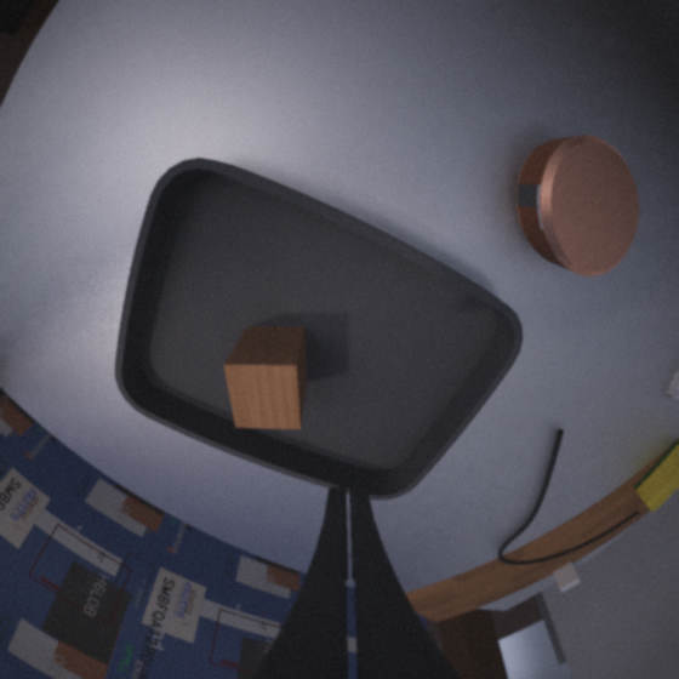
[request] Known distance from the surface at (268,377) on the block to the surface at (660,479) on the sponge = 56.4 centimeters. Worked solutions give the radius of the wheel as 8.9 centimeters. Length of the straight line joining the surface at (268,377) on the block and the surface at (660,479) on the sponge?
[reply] Straight line: 56.4 centimeters.
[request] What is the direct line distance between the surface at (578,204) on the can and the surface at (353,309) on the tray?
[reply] It comes to 16.2 centimeters.
